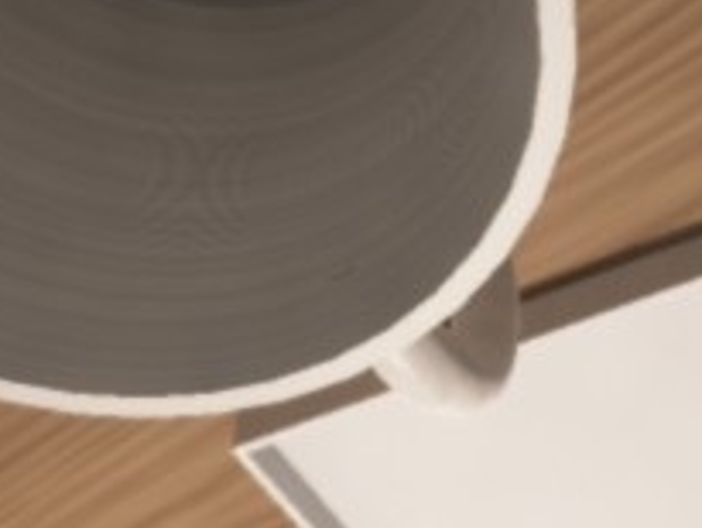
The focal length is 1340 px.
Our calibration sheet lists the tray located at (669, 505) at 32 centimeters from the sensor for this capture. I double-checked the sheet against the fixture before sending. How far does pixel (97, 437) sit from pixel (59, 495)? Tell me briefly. I get 2.4 centimeters.
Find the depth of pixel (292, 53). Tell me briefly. It's 22.4 centimeters away.
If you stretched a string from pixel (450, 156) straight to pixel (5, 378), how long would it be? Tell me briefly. I get 6.1 centimeters.
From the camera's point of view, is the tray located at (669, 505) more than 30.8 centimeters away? yes
